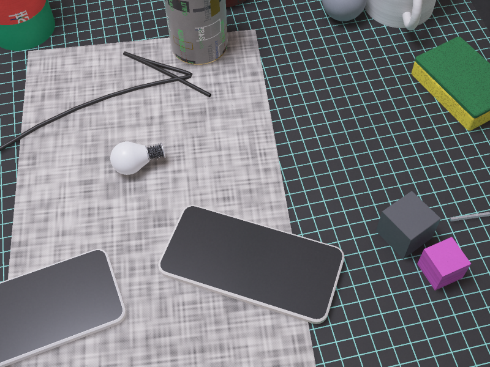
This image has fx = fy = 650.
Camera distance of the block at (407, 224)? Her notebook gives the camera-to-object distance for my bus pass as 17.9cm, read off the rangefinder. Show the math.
Real size ≈ 5.1 cm
Endpoints: (387, 243), (426, 205)
Size in pixels = √((426 - 387)² + (243 - 205)²) = 54 px
Distance = focal length × real size / size in pixels = 650 × 5.1 / 54 = 61.4 cm
